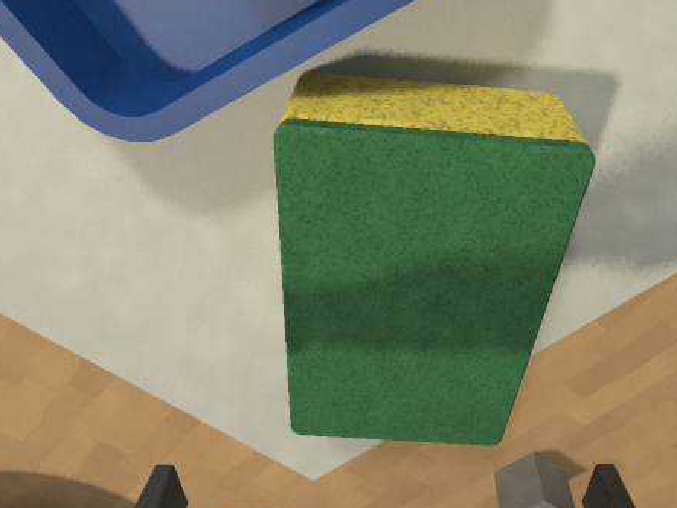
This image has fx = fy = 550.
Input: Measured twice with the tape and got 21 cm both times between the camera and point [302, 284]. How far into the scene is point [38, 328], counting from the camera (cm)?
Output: 31.6 cm
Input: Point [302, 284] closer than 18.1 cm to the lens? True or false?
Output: False
